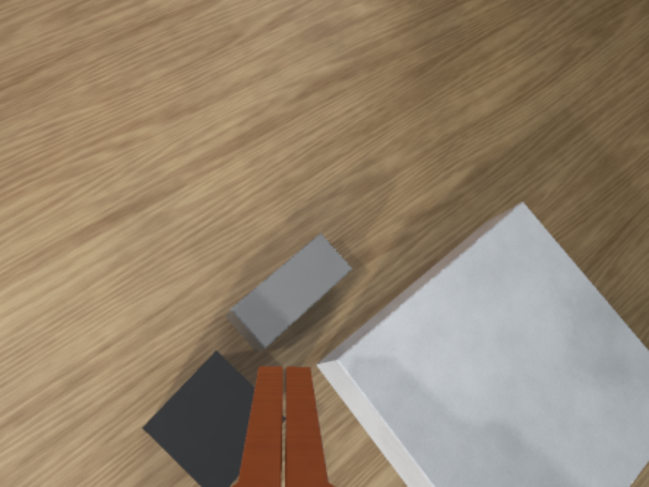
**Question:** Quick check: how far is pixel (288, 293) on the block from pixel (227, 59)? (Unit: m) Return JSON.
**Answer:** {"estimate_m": 0.164}

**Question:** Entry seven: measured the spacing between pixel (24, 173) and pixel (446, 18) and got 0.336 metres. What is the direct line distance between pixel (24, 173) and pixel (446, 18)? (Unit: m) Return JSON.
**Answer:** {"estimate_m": 0.336}

